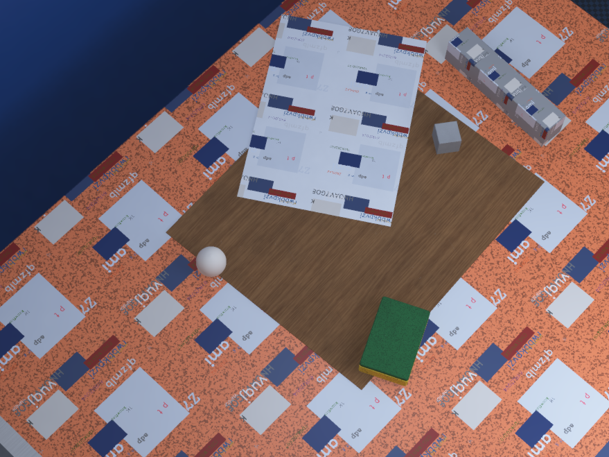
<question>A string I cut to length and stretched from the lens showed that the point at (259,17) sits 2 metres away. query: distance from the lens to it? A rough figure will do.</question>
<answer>Based on your figure, 2 metres.</answer>
